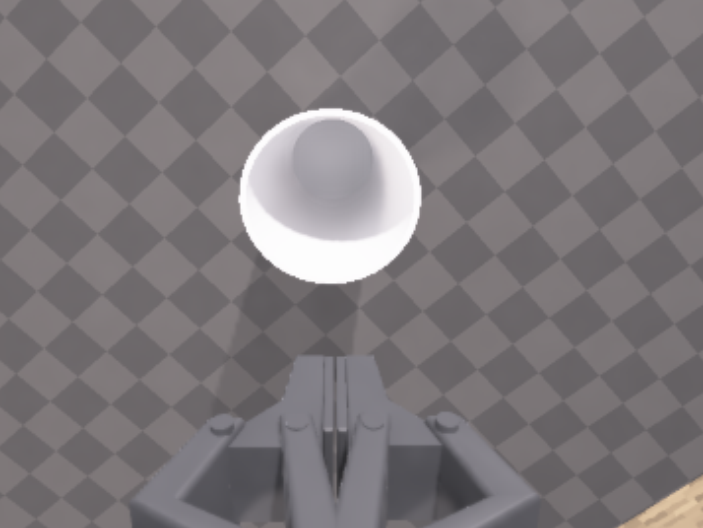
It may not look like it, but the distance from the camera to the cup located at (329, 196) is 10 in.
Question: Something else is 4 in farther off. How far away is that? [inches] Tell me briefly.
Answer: It works out to 14 in.

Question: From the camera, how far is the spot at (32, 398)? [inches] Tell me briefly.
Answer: Depth: 11.9 in.

